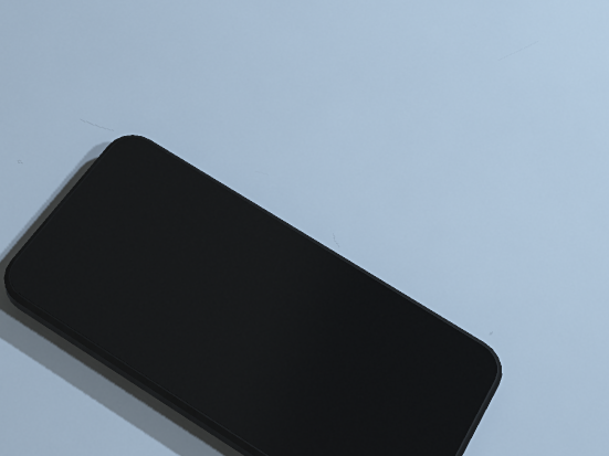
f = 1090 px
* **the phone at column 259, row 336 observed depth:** 13 inches.
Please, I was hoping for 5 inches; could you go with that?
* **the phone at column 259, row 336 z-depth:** 13 inches.
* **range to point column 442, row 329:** 13 inches.
